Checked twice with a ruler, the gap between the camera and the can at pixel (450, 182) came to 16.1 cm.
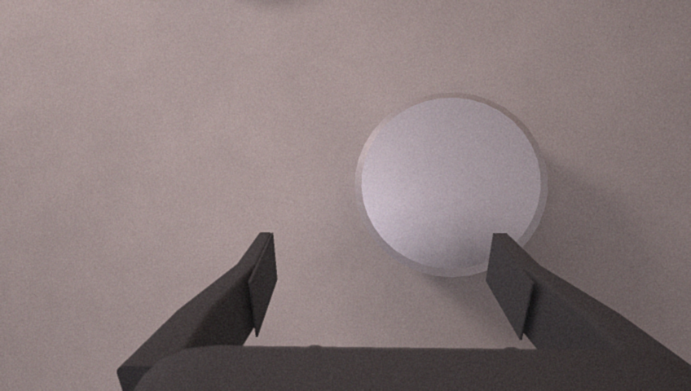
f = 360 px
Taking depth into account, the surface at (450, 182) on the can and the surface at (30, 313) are 28.9 cm apart.
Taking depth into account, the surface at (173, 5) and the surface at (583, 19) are 25.2 cm apart.
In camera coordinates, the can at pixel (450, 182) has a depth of 16.1 cm.
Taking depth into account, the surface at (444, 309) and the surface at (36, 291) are 27 cm apart.
